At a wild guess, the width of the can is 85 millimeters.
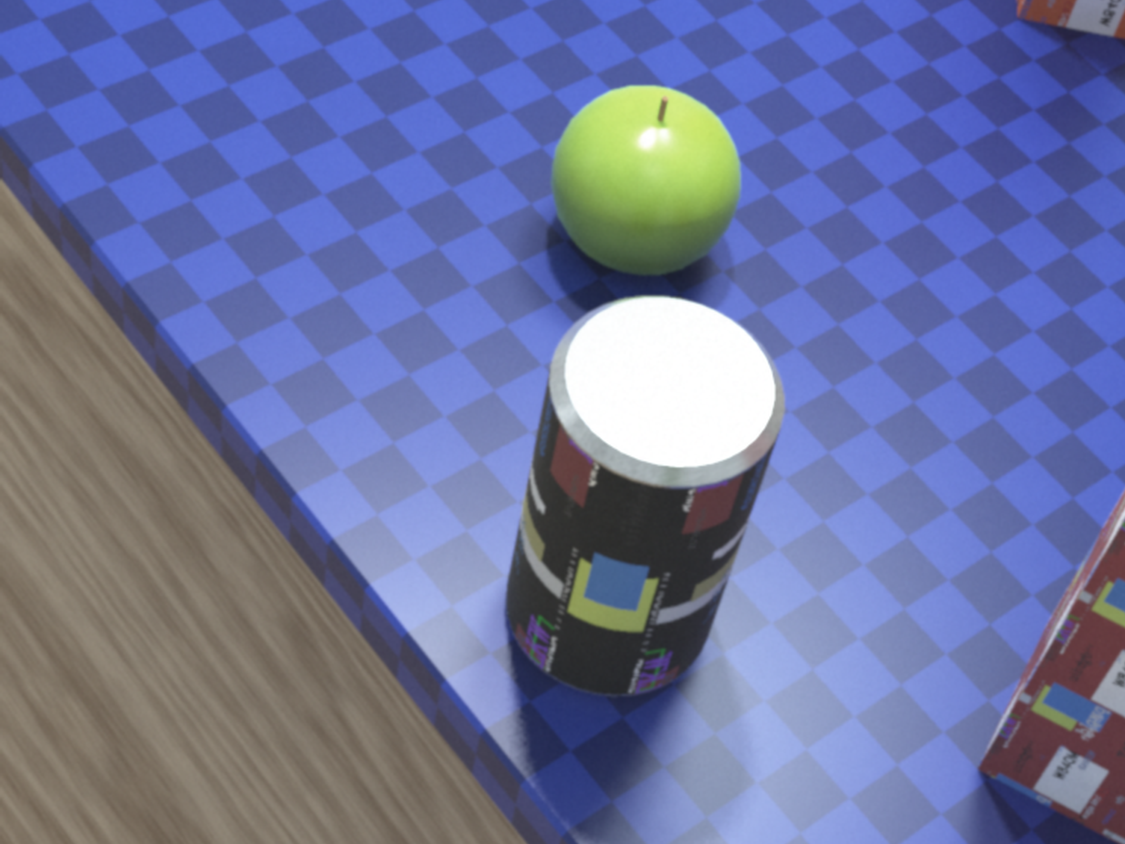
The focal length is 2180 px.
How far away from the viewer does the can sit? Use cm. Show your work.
Physical size ≈ 6.4 cm
Endpoints: (531, 461), (745, 532)
Size in the image = √((745 - 531)² + (532 - 461)²) = 225 px
Depth = focal length · physical size / size in the image = 2180 · 6.4 / 225 = 62.0 cm
